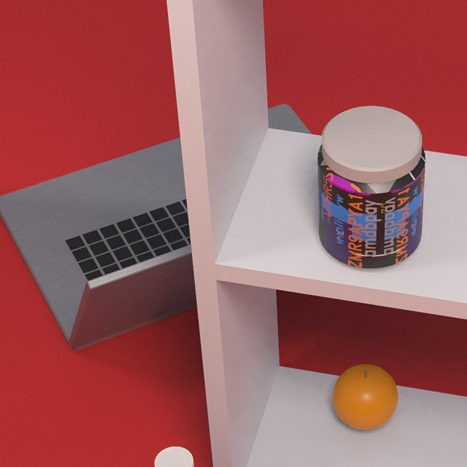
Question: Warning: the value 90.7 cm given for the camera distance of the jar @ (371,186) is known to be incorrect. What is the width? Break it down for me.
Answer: Depth ≈ 109.6 cm
Edge pixels: (318, 187), (424, 187)
Size in the image = 424 - 318 = 106 px
Focal length ≈ 1500 px
Real size = depth * size in the image / focal length = 109.6 * 106 / 1500 = 7.7 cm
